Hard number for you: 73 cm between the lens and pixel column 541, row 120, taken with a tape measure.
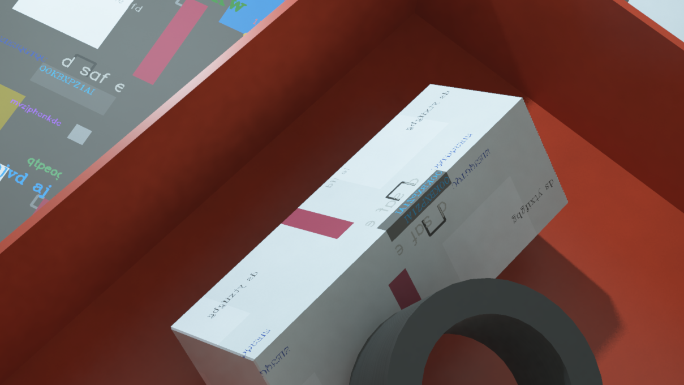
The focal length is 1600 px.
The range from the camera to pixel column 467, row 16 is 72.7 cm.
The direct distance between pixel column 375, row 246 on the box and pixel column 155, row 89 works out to 16.9 cm.
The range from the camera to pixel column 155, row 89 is 72.5 cm.
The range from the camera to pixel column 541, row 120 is 73 cm.
